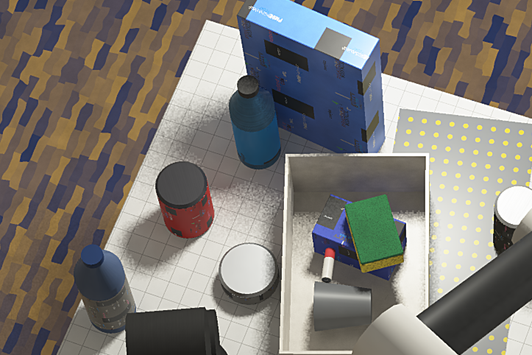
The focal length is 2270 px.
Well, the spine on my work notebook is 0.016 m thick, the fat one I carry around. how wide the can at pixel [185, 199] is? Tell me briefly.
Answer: That'd be about 0.07 m.
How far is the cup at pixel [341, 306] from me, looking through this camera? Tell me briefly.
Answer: Approximately 3.14 m.
